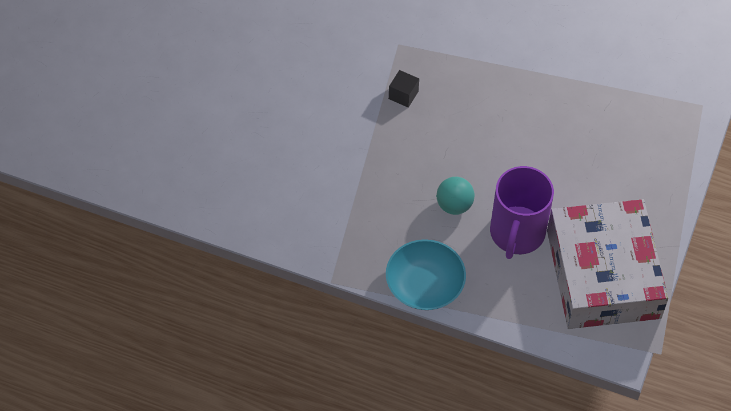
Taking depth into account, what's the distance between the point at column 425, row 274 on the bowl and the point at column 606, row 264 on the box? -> 0.26 meters
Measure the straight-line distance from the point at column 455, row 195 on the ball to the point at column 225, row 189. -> 0.35 meters
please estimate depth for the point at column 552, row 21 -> 2.8 meters
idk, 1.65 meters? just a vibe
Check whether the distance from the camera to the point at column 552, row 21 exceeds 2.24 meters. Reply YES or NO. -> YES
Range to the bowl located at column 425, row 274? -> 2.55 meters
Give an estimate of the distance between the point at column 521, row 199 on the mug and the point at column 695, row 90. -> 0.36 meters
